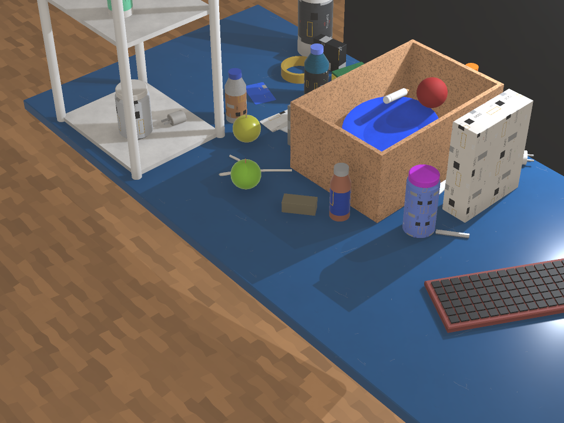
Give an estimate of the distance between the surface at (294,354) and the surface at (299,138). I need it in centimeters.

94

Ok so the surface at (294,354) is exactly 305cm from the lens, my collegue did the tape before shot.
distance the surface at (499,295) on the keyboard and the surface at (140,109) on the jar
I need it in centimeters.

91

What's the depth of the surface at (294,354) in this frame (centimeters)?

305

